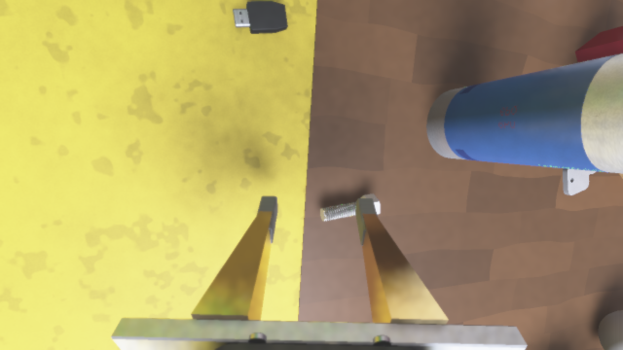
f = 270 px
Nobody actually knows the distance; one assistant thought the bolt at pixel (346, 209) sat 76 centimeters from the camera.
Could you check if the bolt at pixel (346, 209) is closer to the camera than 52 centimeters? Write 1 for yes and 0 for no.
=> 1
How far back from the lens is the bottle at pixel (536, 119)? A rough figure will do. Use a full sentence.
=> The camera sees the bottle at pixel (536, 119) at a depth of 11 centimeters.
